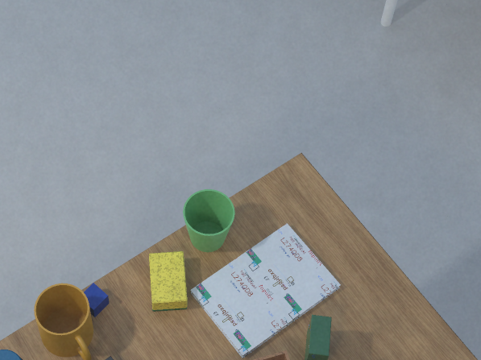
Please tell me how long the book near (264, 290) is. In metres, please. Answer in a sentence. It comes to about 0.21 metres.
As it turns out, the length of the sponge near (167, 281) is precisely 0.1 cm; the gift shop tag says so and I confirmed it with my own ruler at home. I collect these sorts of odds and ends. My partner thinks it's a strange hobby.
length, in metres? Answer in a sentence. I think there's been a mix-up: it looks like 0.1 metres, not 0.1 cm.
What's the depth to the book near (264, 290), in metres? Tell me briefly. Around 1.91 metres.
